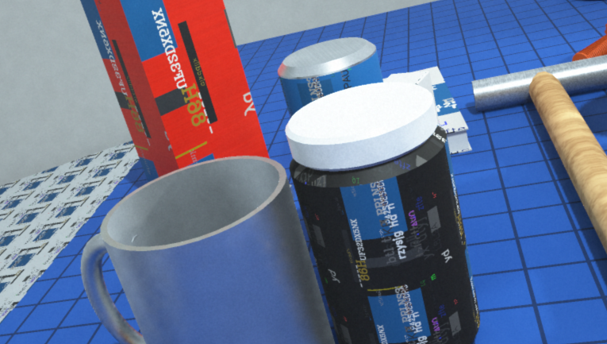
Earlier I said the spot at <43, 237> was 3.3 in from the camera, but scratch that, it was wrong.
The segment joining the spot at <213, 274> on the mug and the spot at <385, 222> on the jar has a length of 2.9 in.
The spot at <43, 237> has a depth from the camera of 102.2 in.
